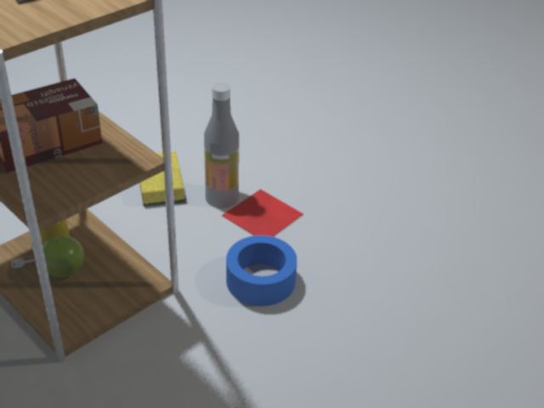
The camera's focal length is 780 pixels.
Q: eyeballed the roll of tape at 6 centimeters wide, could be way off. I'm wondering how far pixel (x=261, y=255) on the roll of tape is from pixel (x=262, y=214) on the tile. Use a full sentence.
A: A straight line from pixel (x=262, y=214) on the tile to pixel (x=261, y=255) on the roll of tape would be 12 centimeters long.
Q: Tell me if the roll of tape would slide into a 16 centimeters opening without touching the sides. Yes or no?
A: Yes.
